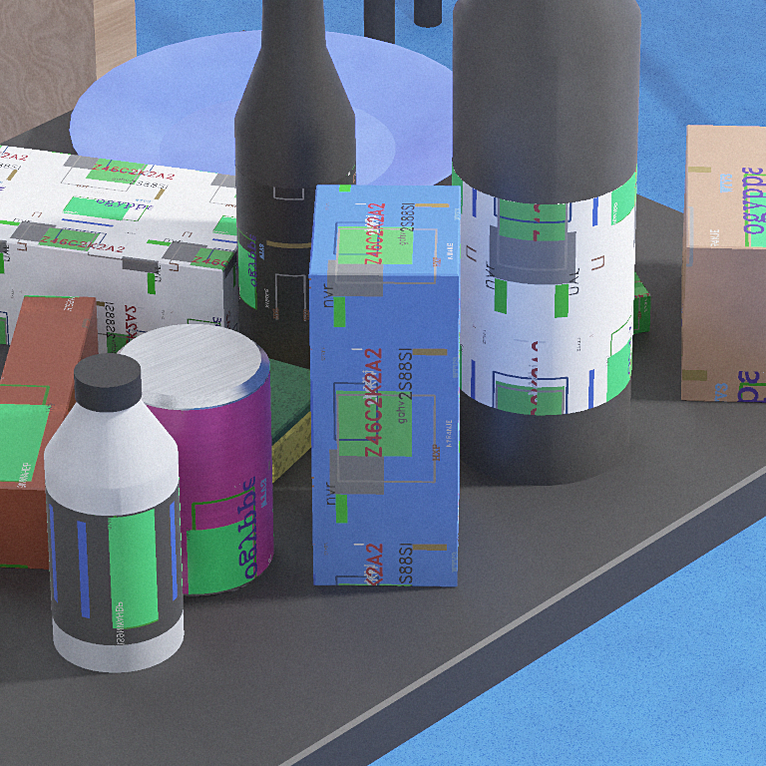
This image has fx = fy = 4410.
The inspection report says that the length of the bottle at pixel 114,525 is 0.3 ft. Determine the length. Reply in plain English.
It's 0.3 ft long.
